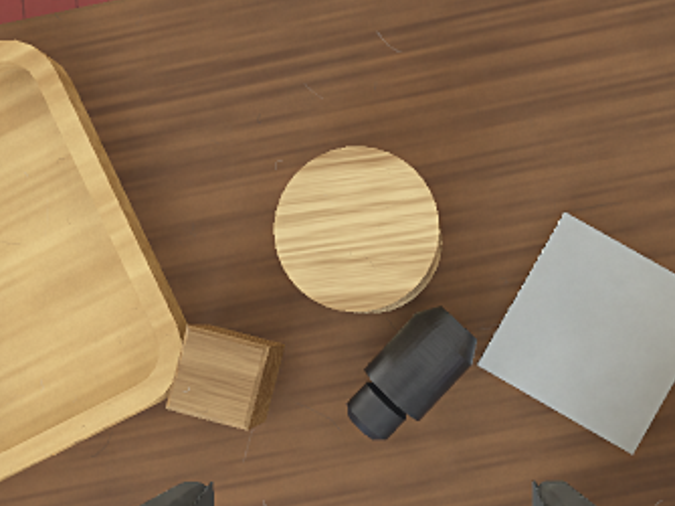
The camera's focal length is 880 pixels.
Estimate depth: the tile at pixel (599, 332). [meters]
0.27
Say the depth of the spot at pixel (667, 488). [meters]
0.27
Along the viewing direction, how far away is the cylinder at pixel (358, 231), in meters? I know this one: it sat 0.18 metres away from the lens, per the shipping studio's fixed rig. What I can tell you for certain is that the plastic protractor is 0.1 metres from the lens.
0.18
